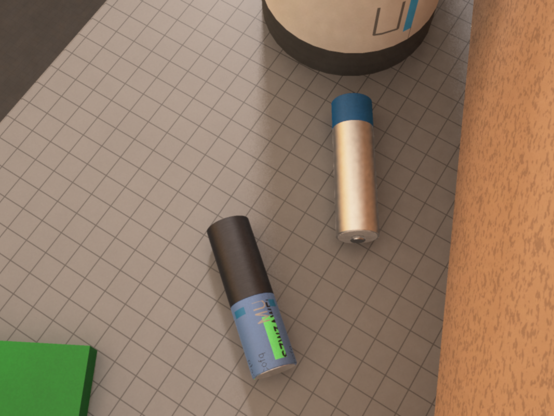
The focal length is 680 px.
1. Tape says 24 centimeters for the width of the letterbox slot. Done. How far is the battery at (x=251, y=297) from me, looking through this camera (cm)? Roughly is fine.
21
